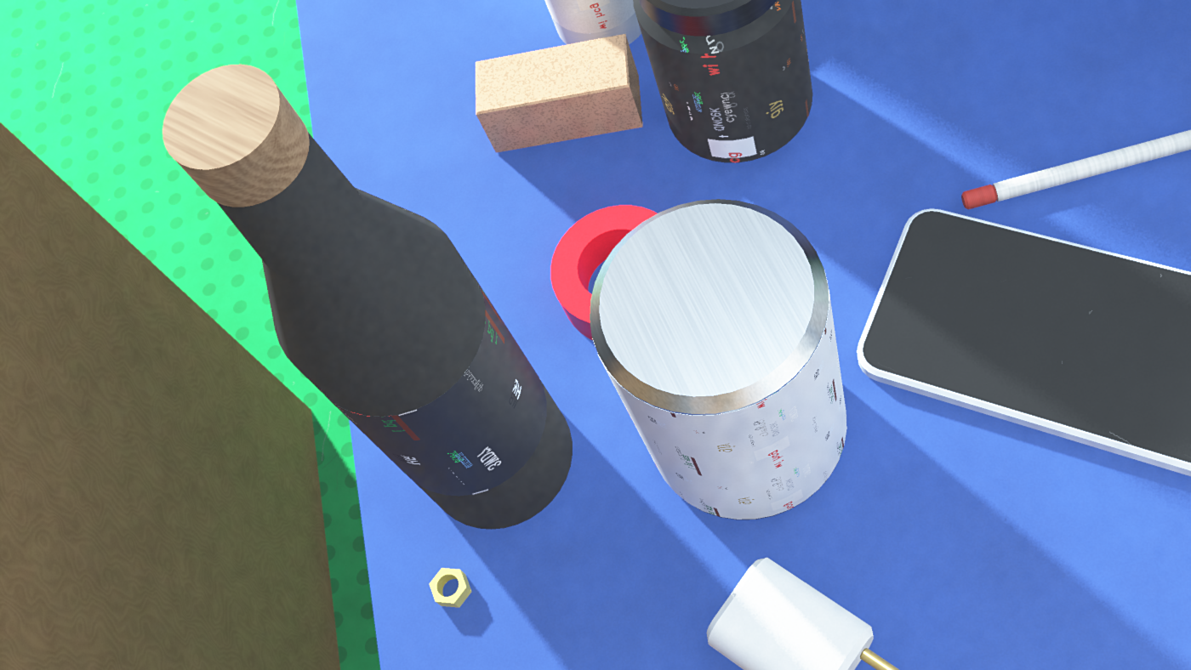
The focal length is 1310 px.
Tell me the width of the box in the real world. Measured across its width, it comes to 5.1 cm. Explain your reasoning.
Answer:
Physical size ~ 5.1 cm, as given
No estimate is needed, so the answer is 5.1 cm.
